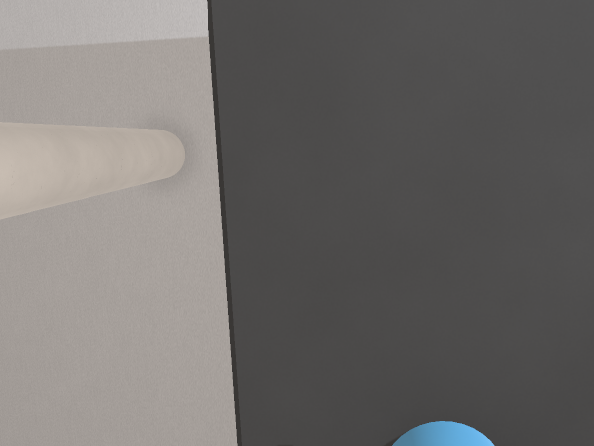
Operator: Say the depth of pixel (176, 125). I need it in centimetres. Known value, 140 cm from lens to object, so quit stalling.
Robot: 140 cm
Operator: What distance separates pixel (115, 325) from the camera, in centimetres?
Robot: 148.4 cm
